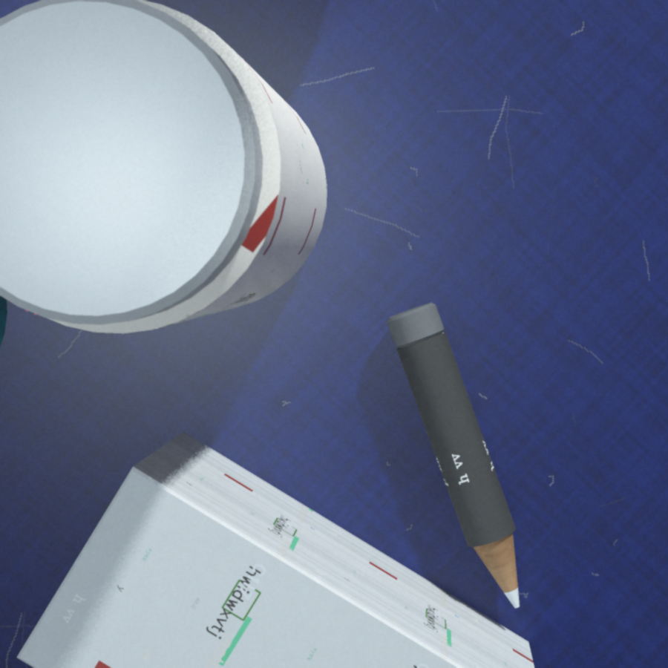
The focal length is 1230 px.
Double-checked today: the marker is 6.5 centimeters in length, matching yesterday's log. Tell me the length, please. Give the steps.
Physical size ≈ 6.5 cm (as stated)
Answer: 6.5 cm
